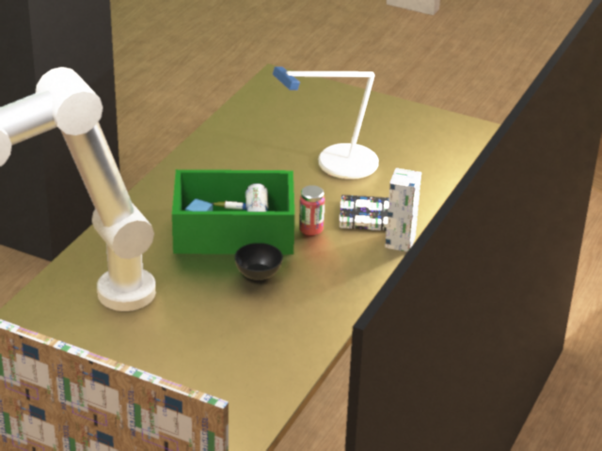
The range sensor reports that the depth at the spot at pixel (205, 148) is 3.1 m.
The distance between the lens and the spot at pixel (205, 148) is 3.1 m.
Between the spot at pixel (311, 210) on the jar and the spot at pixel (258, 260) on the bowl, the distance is 0.15 m.
